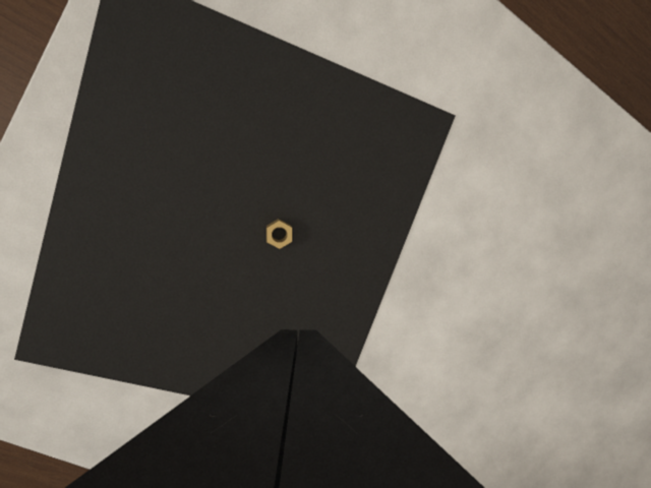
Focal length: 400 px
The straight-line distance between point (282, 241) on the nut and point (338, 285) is 2.5 inches.
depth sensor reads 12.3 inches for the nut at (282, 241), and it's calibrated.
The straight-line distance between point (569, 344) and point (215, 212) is 14.1 inches.
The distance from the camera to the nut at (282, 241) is 12.3 inches.
